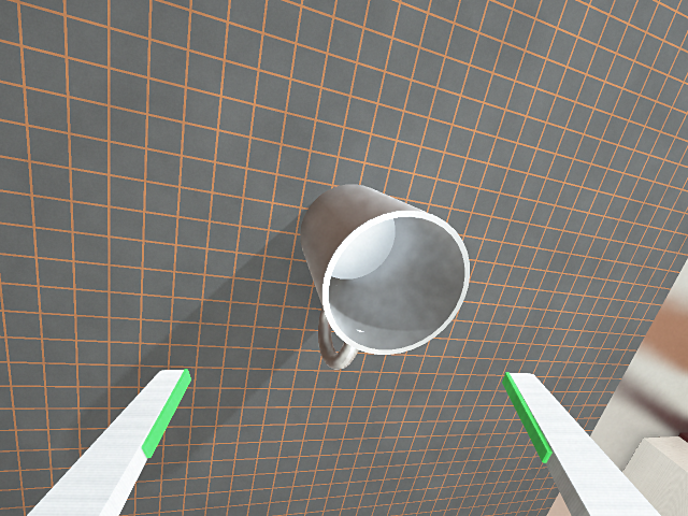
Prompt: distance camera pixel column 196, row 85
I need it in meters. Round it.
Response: 0.2 meters

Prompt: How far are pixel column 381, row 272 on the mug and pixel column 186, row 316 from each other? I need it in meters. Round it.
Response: 0.16 meters

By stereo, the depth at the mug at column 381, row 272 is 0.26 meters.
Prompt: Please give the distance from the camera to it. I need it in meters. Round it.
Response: 0.26 meters

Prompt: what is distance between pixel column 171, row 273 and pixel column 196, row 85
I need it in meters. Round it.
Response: 0.13 meters

